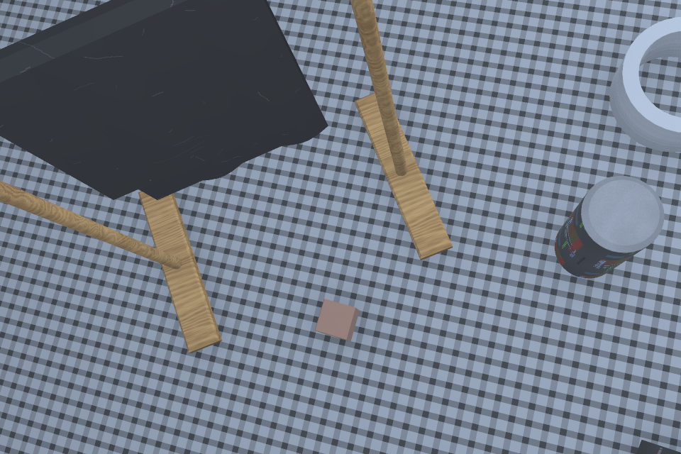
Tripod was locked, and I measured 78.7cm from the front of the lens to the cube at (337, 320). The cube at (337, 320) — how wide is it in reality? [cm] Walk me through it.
Depth ≈ 78.7 cm (given)
Edge pixels: (319, 314), (354, 325)
Size in the image = √((354 - 319)² + (325 - 314)²) = 37 px
Focal length ≈ 690 px
True size = depth × size in the image / focal length = 78.7 × 37 / 690 = 4.2 cm
